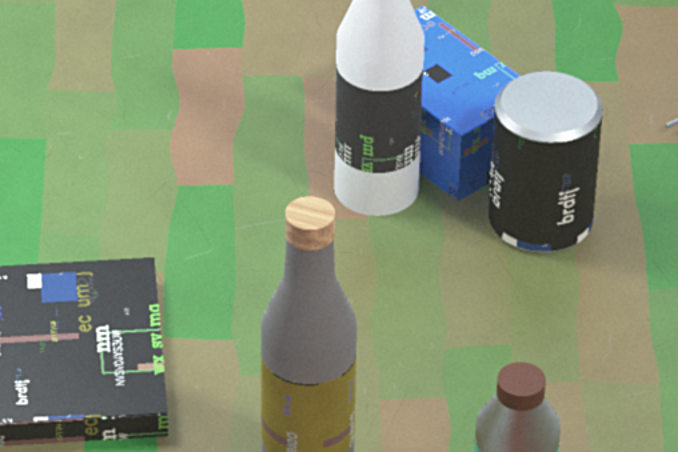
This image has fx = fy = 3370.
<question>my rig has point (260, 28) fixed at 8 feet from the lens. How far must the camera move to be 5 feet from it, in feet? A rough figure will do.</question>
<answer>3 feet</answer>
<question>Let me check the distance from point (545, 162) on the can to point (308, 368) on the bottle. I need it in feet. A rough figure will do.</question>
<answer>1 foot</answer>
